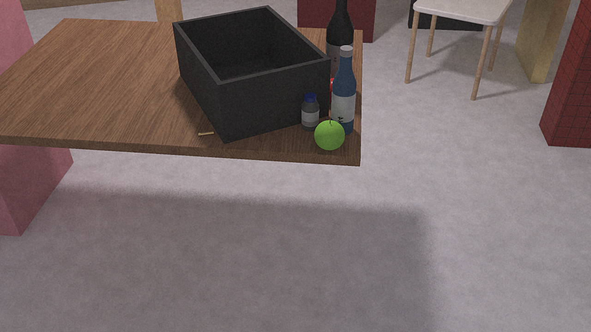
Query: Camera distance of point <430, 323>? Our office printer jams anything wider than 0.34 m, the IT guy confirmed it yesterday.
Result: ~1.77 m
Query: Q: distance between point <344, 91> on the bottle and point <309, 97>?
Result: ~0.1 m
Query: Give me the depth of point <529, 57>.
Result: ~3.05 m
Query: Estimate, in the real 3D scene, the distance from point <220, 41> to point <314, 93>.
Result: ~0.42 m
